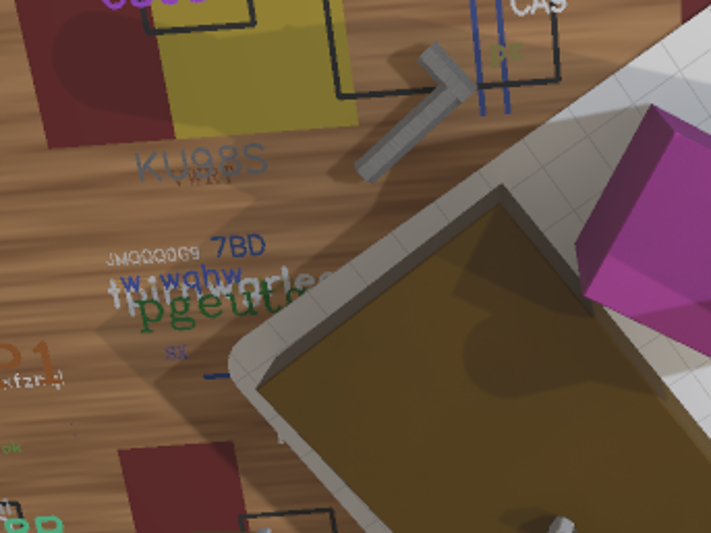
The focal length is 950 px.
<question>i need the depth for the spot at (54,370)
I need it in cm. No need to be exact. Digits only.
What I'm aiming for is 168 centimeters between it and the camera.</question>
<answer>41</answer>
